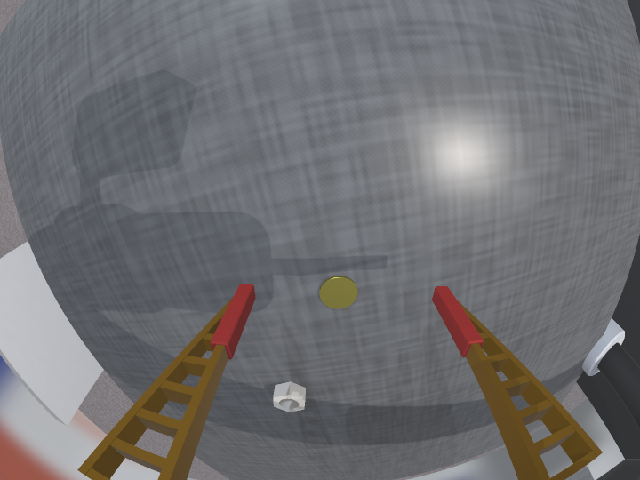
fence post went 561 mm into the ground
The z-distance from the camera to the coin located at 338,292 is 154 mm.
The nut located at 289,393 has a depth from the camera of 180 mm.
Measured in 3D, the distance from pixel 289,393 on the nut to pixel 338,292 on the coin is 99 mm.
